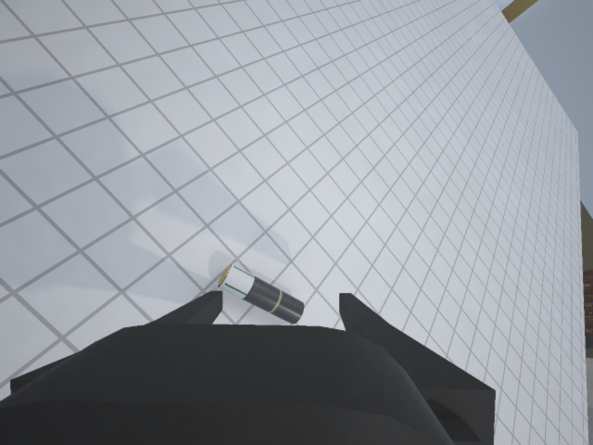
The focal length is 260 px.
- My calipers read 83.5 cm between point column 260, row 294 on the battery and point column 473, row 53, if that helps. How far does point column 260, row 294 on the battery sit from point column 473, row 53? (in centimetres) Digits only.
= 83.5
